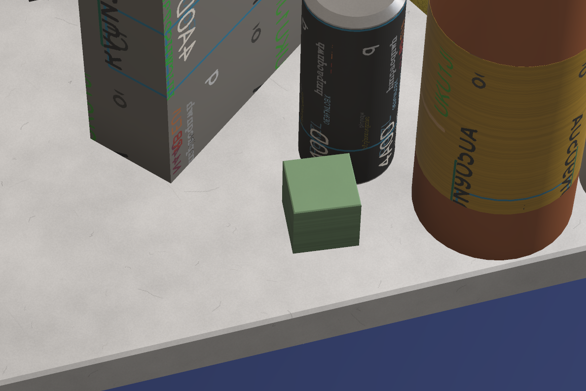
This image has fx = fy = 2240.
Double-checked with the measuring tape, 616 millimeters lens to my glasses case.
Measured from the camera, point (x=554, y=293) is 1950 millimeters away.
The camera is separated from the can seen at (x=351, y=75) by 1143 millimeters.
